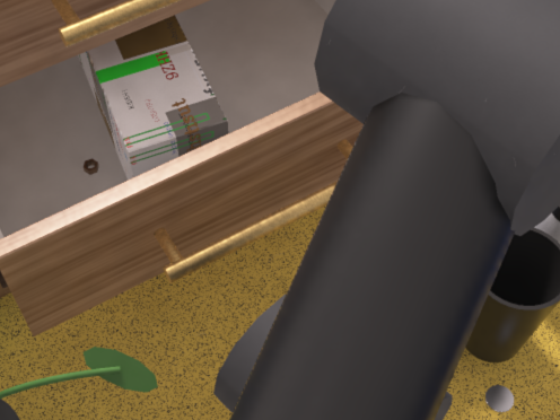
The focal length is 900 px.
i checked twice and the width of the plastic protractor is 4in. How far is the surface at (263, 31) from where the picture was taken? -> 28in.
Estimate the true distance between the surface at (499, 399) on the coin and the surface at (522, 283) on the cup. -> 3in.
